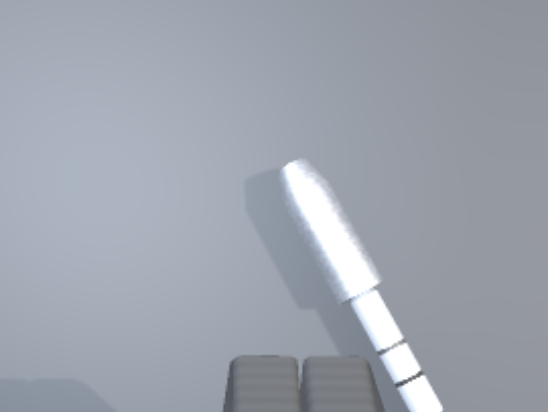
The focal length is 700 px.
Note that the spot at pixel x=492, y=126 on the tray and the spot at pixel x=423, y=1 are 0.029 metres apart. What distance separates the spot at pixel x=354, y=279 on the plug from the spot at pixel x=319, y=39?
Around 0.051 metres.
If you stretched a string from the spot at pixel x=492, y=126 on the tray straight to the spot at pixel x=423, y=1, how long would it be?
0.029 metres.
